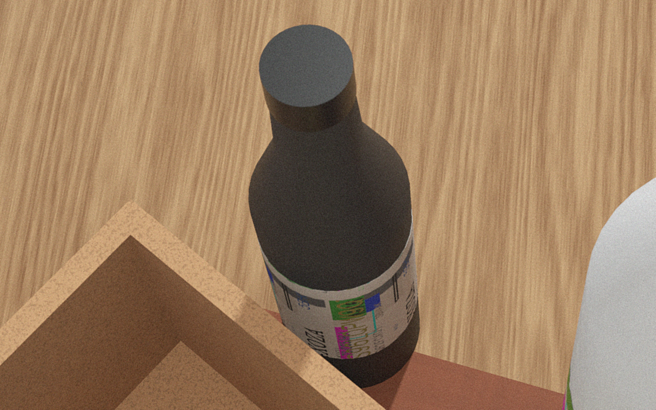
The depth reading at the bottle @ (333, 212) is 545mm.
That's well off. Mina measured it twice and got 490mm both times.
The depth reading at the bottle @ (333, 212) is 490mm.
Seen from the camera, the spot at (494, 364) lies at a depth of 620mm.
